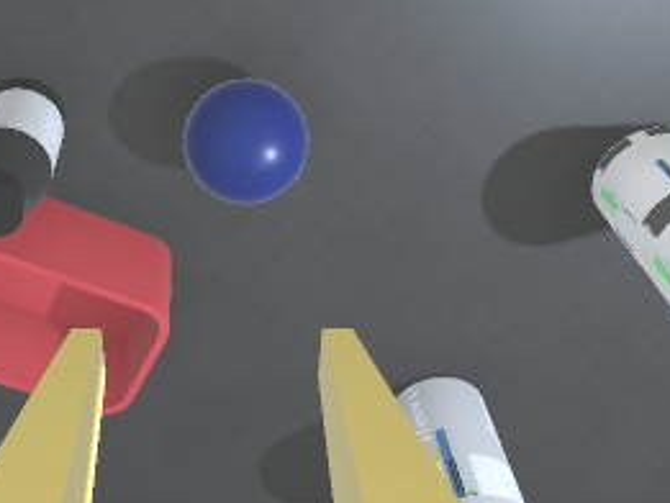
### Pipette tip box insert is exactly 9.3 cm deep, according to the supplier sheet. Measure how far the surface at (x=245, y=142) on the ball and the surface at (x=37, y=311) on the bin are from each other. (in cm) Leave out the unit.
20.7

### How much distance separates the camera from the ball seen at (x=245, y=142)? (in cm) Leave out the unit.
43.7

